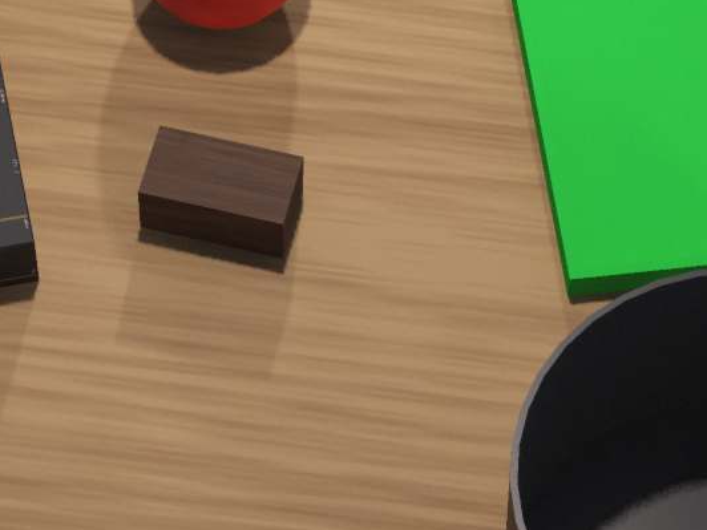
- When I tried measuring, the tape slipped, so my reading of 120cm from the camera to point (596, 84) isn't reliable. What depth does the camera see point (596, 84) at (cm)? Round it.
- It's 162cm away.
